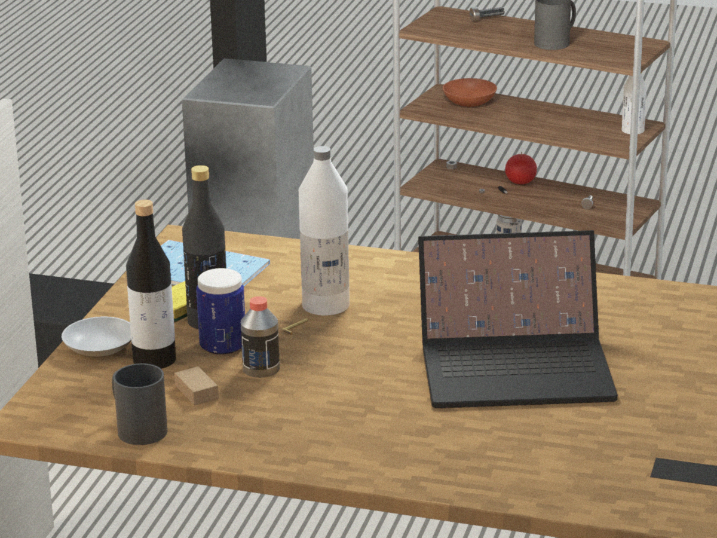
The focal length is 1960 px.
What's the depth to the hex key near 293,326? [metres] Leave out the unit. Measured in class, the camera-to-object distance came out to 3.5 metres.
3.5
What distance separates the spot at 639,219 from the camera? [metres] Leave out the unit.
4.74
